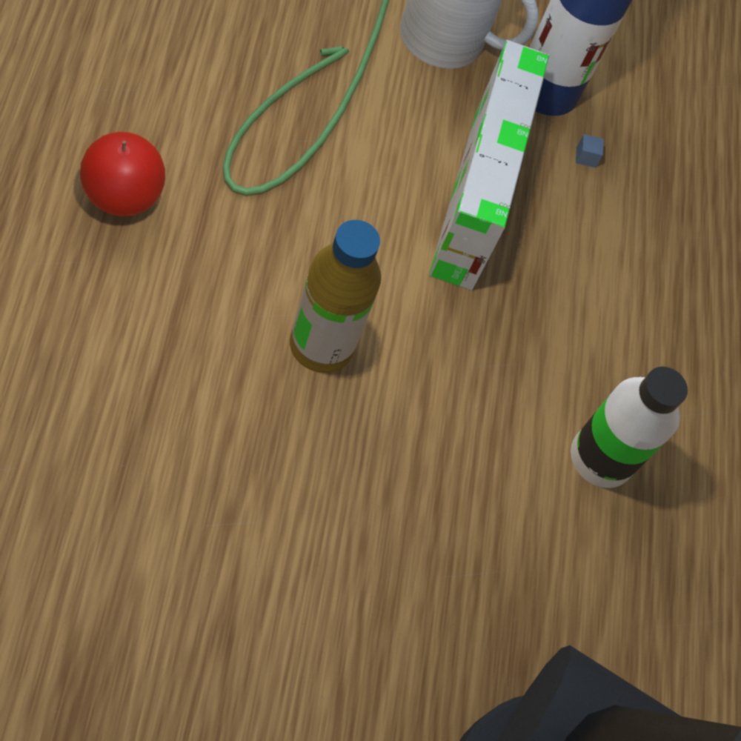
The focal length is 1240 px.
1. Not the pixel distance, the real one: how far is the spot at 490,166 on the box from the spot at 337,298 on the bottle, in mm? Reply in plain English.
Roughly 182 mm.
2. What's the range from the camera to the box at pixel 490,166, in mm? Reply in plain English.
Depth: 938 mm.
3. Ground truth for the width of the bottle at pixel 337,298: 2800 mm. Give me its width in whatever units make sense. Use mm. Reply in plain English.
I think there's been a mix-up: it looks like 49 mm, not 2800 mm.
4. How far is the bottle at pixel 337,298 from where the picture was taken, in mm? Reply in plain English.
The camera is 842 mm from the bottle at pixel 337,298.
